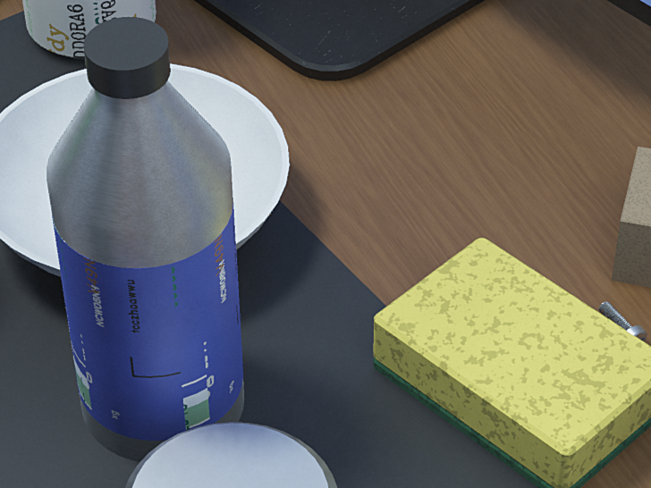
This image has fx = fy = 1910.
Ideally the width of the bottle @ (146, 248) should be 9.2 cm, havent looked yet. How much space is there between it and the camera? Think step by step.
True size ≈ 6.8 cm
Edges: (57, 249), (234, 224)
Size in the image = √((234 - 57)² + (249 - 224)²) = 179 px
Depth = focal length · true size / size in the image = 1910 · 6.8 / 179 = 72.6 cm
